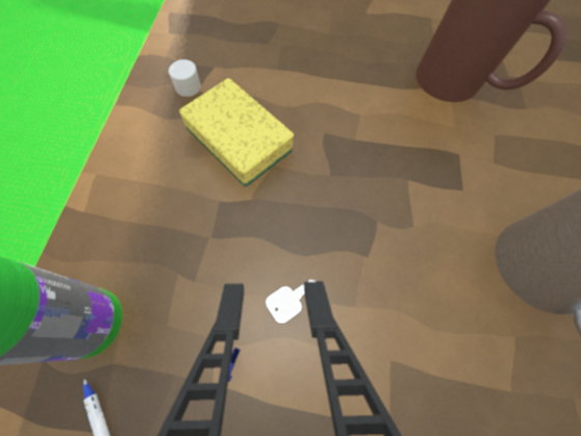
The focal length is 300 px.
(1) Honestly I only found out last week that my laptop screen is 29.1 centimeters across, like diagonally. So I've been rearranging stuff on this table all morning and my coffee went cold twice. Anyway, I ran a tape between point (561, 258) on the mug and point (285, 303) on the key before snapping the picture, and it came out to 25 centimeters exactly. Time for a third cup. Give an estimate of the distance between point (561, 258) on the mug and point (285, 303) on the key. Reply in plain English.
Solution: The straight-line distance between point (561, 258) on the mug and point (285, 303) on the key is 25 centimeters.
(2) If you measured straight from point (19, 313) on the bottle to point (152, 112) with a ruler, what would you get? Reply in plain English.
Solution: The direct distance between point (19, 313) on the bottle and point (152, 112) works out to 31.3 centimeters.
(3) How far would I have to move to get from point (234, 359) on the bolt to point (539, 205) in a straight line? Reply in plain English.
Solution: The distance from point (234, 359) on the bolt to point (539, 205) is 39.7 centimeters.
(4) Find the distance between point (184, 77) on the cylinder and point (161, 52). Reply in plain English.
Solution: The vector from point (184, 77) on the cylinder to point (161, 52) has a length of 10.8 centimeters.
